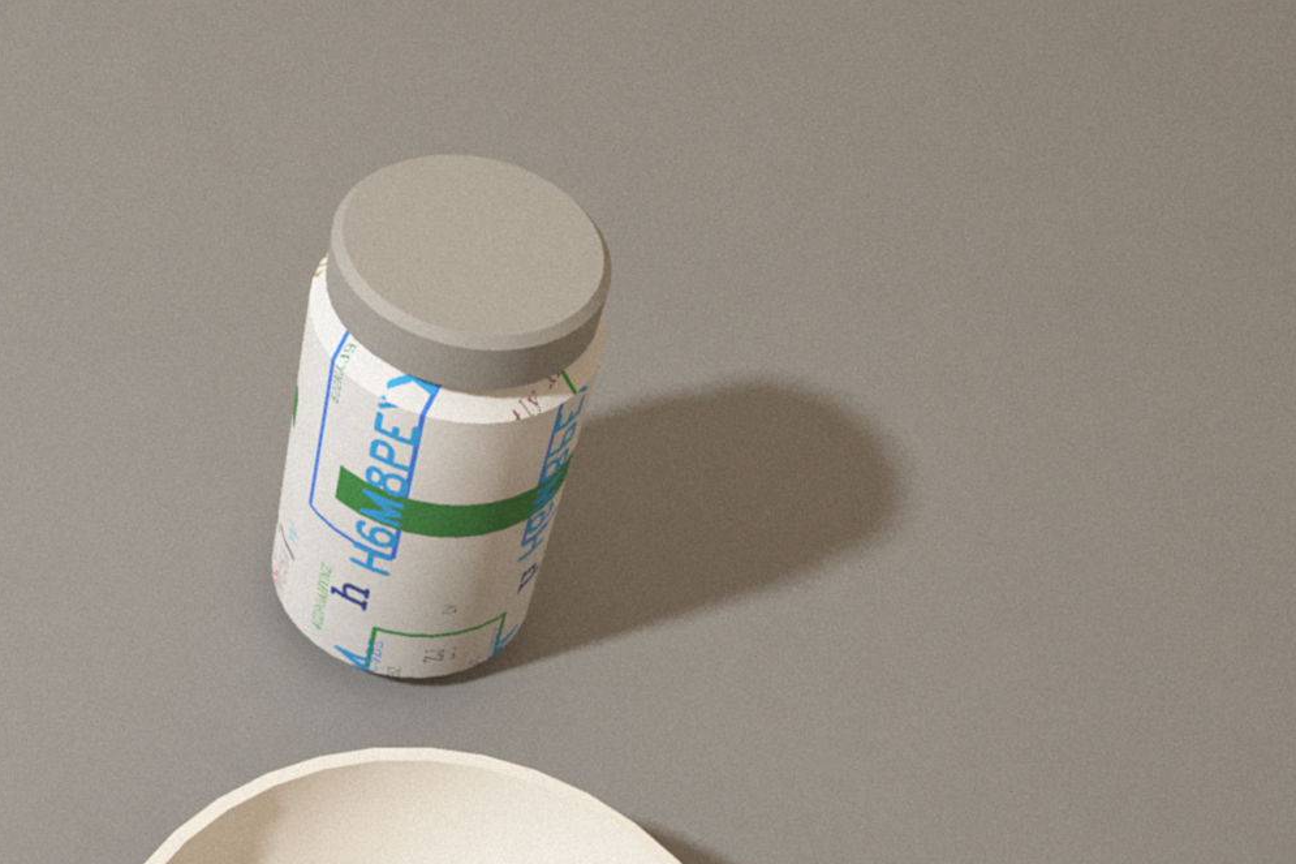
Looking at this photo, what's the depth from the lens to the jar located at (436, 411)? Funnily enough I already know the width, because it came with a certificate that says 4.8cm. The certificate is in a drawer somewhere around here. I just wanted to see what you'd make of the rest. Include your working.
Actual size = 4.8 cm (from the question)
Edges: (296, 396), (577, 436)
Size in the image = √((577 - 296)² + (436 - 396)²) = 284 px
Focal length ≈ 2120 px
Distance = focal length · actual size / size in the image = 2120 · 4.8 / 284 = 35.8 cm
